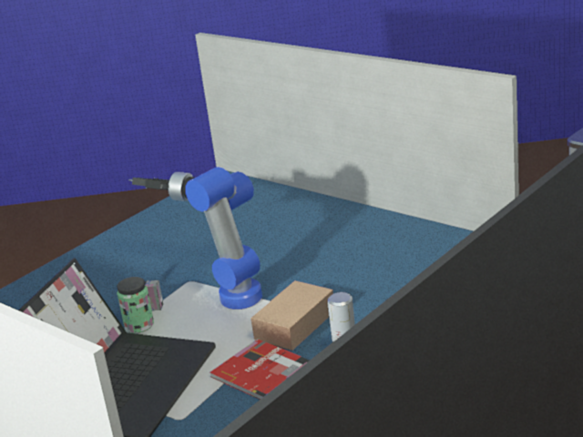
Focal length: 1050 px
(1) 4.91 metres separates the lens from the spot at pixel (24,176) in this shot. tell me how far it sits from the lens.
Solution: 4.91 metres
